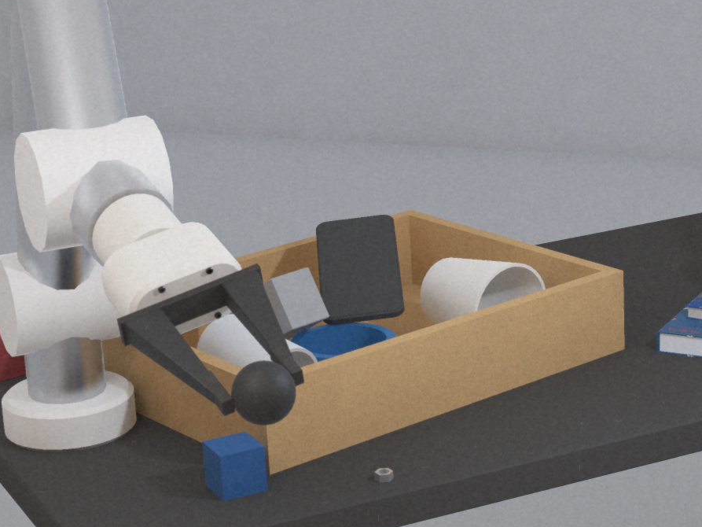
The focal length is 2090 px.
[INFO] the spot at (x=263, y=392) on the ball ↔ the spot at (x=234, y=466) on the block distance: 0.37 m
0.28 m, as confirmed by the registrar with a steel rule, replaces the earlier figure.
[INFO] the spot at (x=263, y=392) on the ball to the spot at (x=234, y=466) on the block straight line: 0.28 m
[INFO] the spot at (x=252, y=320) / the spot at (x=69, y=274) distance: 0.31 m
